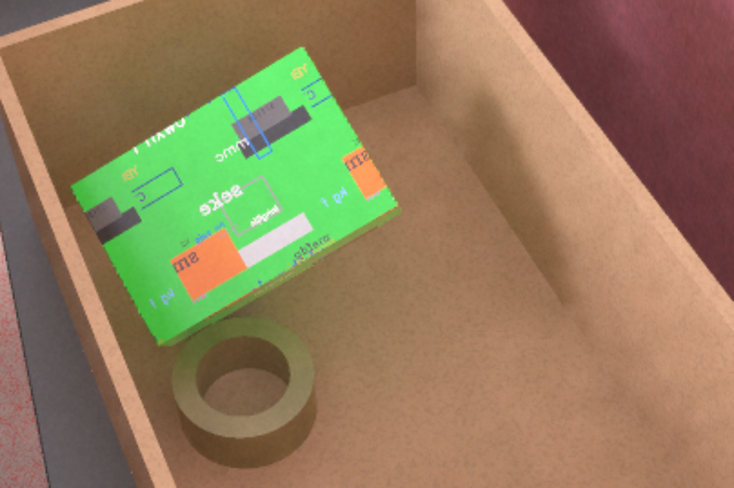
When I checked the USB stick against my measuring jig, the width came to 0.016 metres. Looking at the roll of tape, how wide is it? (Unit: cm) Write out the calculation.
Depth ≈ 120.1 cm
Opposite edges: (173, 392), (315, 392)
Size in pixels = 315 - 173 = 142 px
Focal length ≈ 1520 px
Actual size = depth * size in pixels / focal length = 120.1 * 142 / 1520 = 11.2 cm
